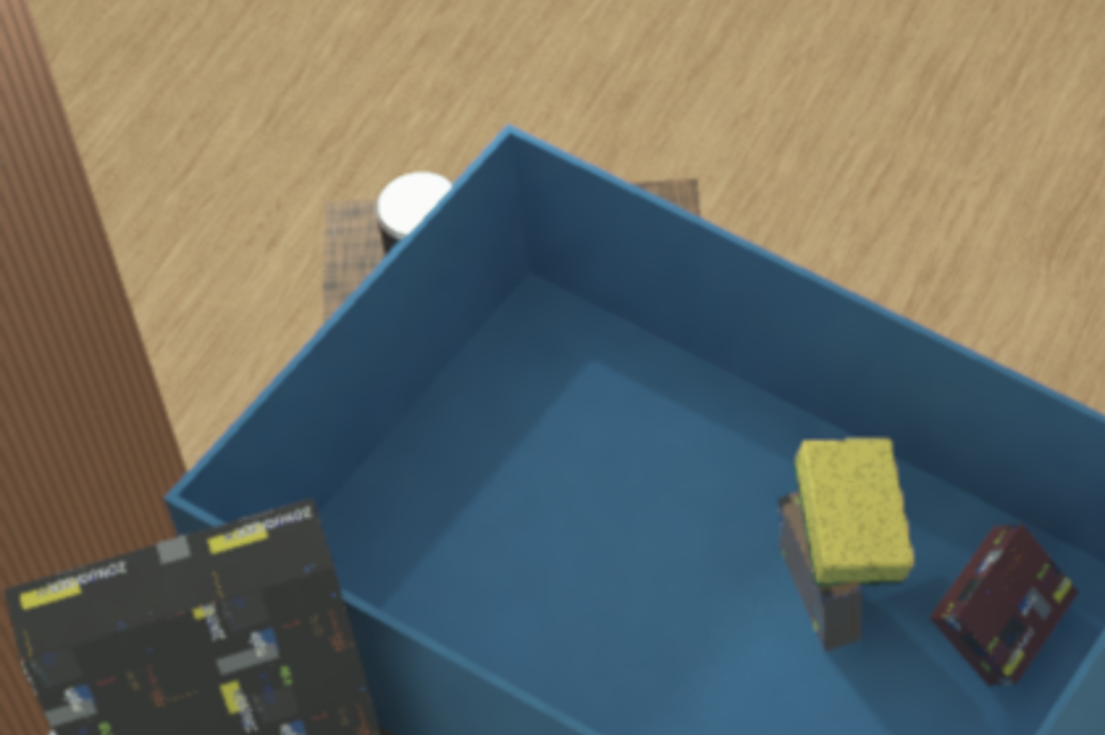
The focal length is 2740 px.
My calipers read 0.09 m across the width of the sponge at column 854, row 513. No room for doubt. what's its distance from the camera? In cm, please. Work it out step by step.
True span = 9.0 cm, as given
Opposite edges: (803, 521), (901, 504)
Span in the image = √((901 − 803)² + (521 − 504)²) = 99 px
Distance from the camera = focal length × true span / span in the image = 2740 × 9.0 / 99 = 249.1 cm
